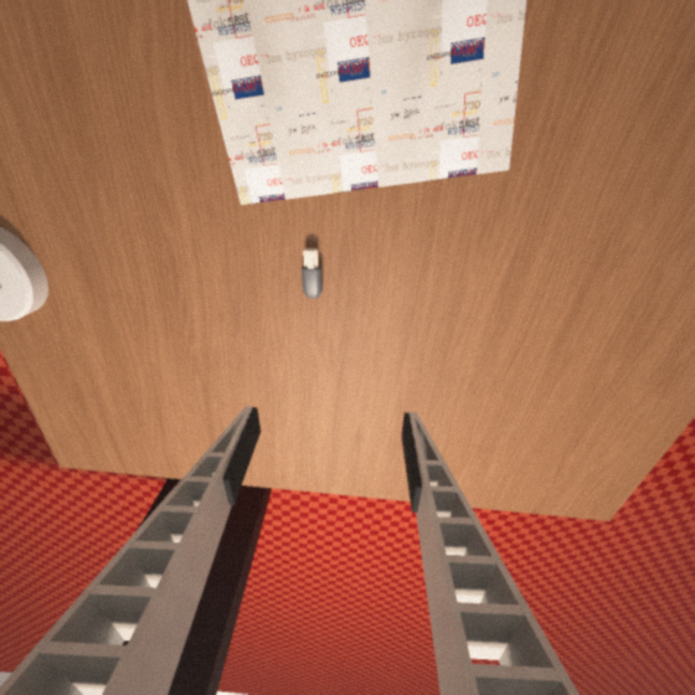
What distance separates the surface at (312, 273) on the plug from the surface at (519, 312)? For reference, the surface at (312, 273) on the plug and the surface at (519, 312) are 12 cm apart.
12 cm

